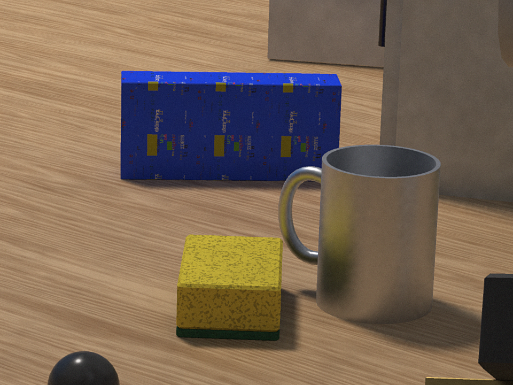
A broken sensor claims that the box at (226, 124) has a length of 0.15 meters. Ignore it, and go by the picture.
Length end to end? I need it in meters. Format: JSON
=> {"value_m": 0.18}
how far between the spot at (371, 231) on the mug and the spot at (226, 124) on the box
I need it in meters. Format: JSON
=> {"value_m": 0.34}
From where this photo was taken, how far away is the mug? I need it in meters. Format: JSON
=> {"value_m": 1.34}
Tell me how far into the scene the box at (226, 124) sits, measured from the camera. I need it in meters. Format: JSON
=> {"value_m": 1.65}
